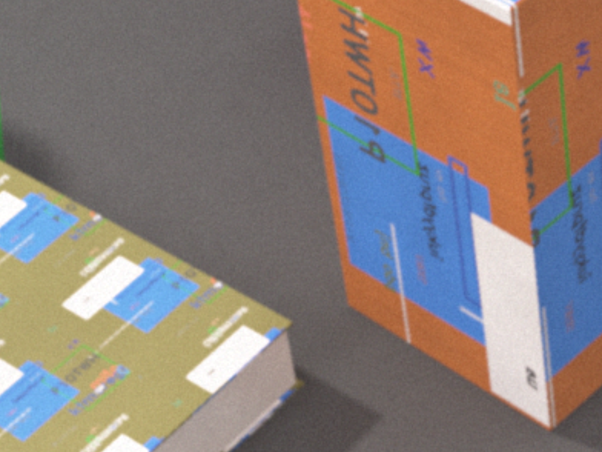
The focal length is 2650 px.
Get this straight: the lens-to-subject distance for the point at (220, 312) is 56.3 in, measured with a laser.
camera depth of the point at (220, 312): 56.3 in.
